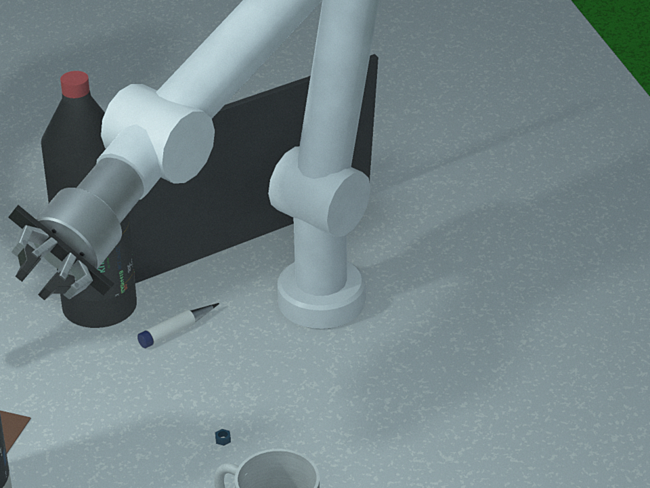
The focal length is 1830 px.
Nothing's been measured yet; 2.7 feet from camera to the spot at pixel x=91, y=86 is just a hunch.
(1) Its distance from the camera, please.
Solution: 8.3 feet
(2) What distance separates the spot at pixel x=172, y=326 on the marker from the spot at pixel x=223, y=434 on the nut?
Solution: 0.6 feet
